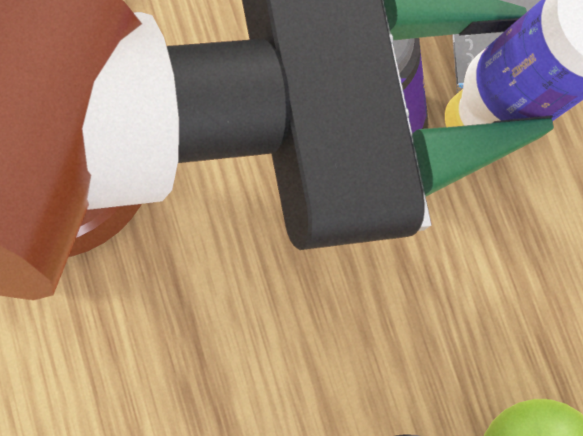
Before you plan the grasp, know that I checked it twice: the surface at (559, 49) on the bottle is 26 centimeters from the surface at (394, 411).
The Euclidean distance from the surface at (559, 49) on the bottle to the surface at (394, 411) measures 26 centimeters.
